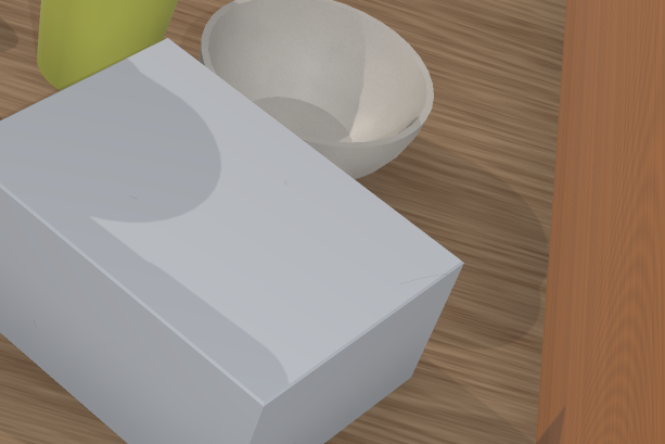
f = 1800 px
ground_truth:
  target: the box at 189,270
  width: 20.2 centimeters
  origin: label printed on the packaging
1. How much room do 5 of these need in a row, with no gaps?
101 centimeters
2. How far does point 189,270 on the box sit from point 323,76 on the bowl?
25.2 centimeters
